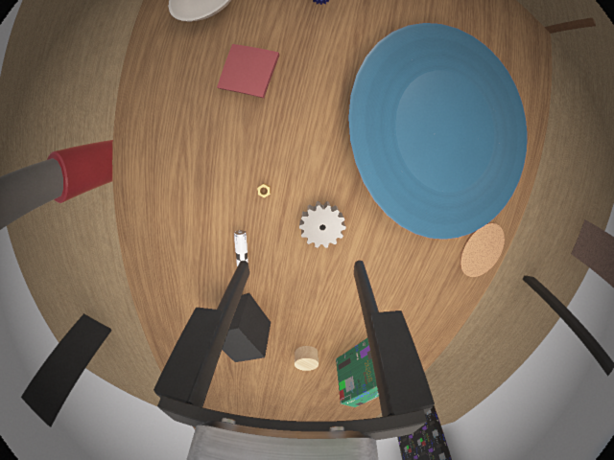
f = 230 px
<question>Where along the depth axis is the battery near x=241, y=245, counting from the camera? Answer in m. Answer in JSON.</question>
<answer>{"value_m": 0.26}</answer>
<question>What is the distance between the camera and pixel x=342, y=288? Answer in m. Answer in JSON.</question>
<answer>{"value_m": 0.3}</answer>
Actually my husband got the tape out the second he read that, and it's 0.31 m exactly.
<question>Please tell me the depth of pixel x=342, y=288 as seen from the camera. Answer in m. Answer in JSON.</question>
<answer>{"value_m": 0.31}</answer>
